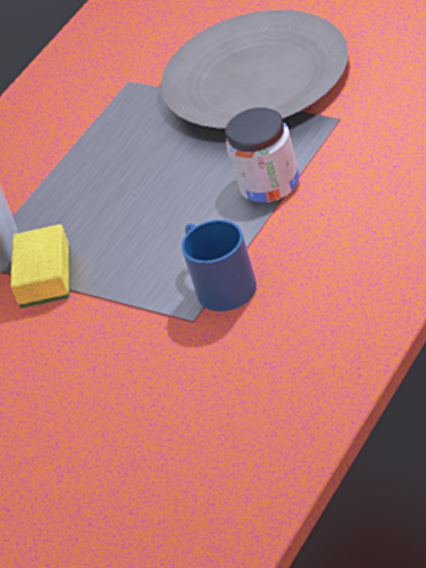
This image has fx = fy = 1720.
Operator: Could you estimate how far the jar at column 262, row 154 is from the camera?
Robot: 2.09 meters, roughly.
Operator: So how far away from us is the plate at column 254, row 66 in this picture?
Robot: Around 2.36 meters.
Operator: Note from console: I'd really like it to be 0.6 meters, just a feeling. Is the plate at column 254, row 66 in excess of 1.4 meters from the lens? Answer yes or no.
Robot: yes
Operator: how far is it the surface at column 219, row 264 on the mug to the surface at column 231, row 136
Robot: That's roughly 0.2 meters.
